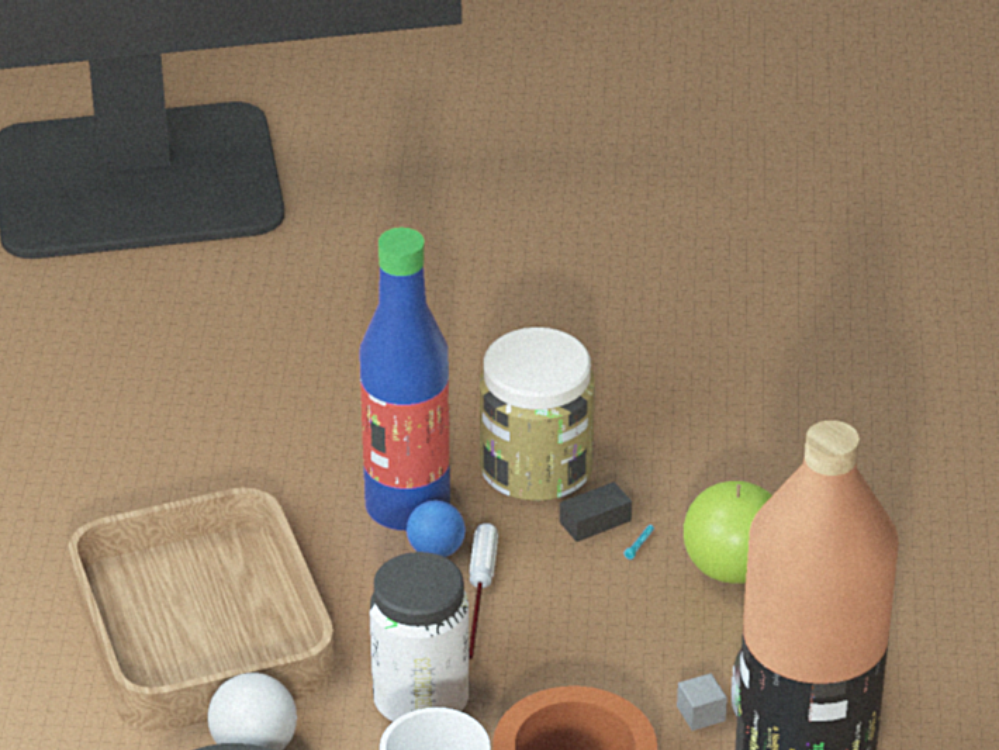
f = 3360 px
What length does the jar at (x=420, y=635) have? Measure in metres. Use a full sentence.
The span of the jar at (x=420, y=635) along its longest direction is 0.1 meters.
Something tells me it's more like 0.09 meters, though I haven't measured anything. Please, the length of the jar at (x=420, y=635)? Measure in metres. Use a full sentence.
The longest visible dimension of the jar at (x=420, y=635) is 0.1 meters.
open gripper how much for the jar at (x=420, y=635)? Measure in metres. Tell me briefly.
In reality, the jar at (x=420, y=635) is 0.06 meters wide.
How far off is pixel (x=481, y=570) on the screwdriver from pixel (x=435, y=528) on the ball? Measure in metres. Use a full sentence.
The Euclidean distance from pixel (x=435, y=528) on the ball to pixel (x=481, y=570) on the screwdriver measures 0.04 meters.
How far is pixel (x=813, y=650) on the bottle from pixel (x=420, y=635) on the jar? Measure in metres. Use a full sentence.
In the real scene, pixel (x=813, y=650) on the bottle and pixel (x=420, y=635) on the jar are separated by 0.28 meters, point to point.
